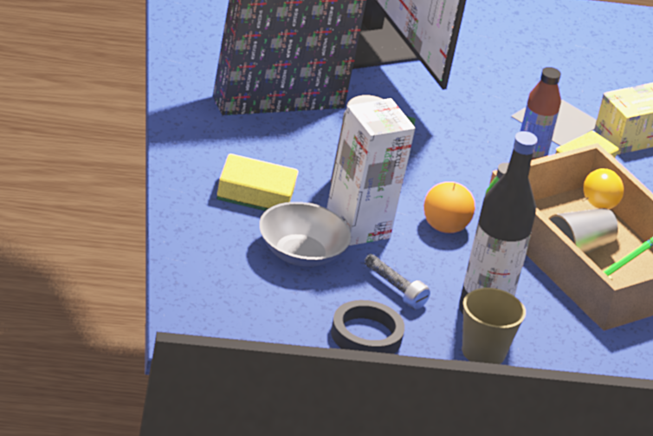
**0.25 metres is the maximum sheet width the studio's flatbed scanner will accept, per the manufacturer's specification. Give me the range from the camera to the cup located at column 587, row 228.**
4.58 metres

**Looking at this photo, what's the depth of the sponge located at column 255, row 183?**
4.58 metres

